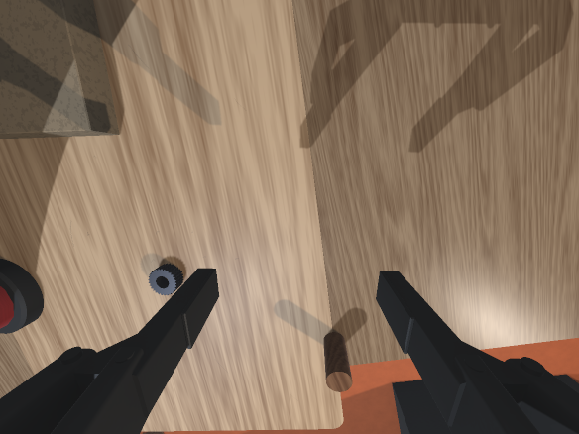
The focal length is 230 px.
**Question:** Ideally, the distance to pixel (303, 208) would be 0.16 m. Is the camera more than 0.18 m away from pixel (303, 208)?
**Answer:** Yes

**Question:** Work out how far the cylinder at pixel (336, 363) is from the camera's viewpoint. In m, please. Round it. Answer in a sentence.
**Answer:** Relative to the camera, the cylinder at pixel (336, 363) sits at a depth of 0.21 m.

